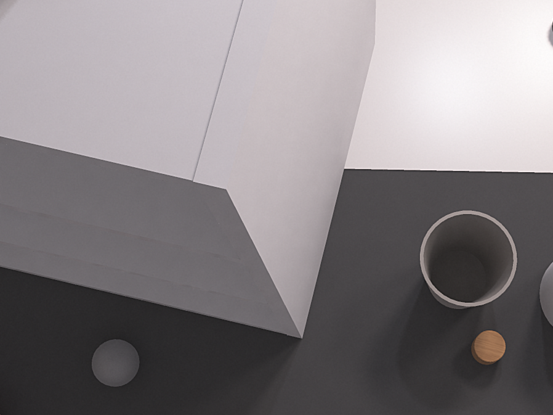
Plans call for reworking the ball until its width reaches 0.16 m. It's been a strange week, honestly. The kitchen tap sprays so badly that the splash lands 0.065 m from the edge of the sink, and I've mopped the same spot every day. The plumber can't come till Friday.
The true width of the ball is 0.042 m.
